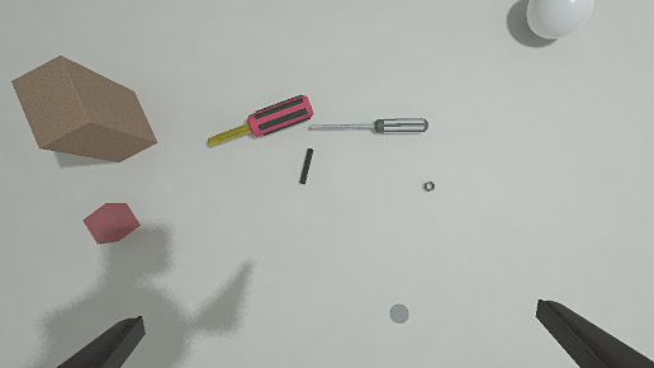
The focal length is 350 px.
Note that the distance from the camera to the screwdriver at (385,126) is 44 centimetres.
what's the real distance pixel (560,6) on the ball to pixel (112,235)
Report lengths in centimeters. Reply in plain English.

I get 60.6 centimetres.

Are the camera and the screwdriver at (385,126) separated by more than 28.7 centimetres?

yes

